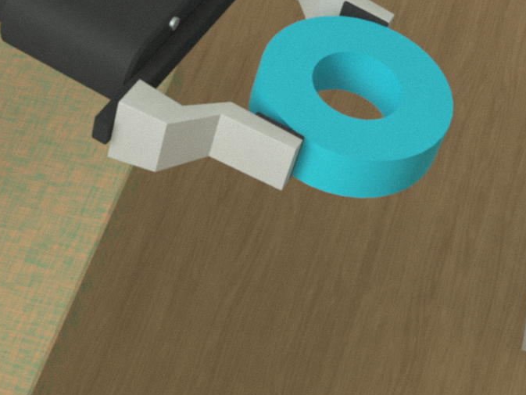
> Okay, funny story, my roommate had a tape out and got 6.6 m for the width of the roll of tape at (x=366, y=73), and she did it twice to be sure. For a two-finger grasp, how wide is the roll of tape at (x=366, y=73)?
About 6.6 centimetres, going by the photo. Is 6.6 m a typo?
